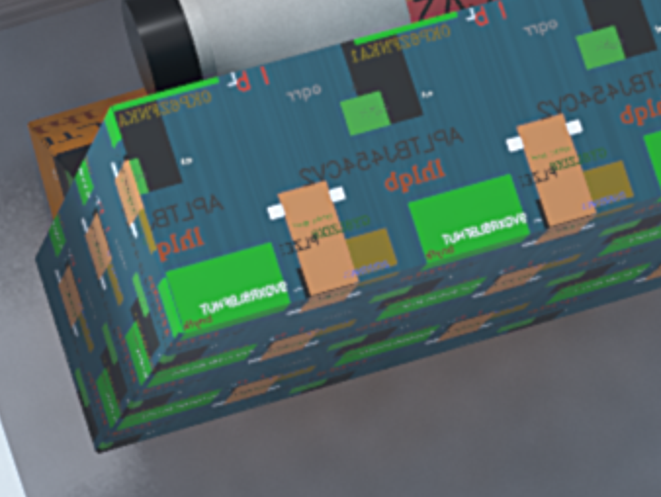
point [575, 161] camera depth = 1.015 m
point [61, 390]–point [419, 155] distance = 0.261 m
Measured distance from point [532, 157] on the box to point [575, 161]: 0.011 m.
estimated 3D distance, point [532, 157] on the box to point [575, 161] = 0.011 m
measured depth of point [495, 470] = 1.332 m
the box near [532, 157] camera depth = 1.086 m
